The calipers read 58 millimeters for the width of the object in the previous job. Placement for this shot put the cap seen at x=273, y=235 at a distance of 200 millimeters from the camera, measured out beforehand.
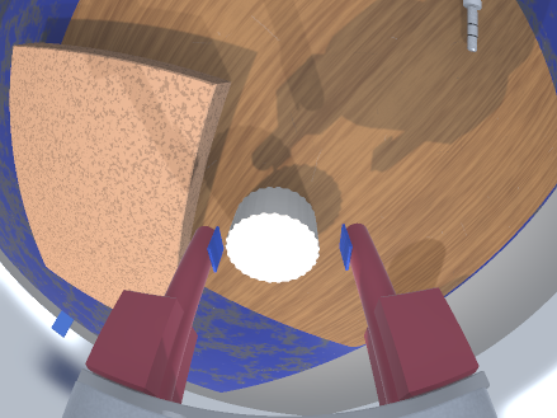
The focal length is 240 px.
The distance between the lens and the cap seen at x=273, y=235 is 200 millimeters.
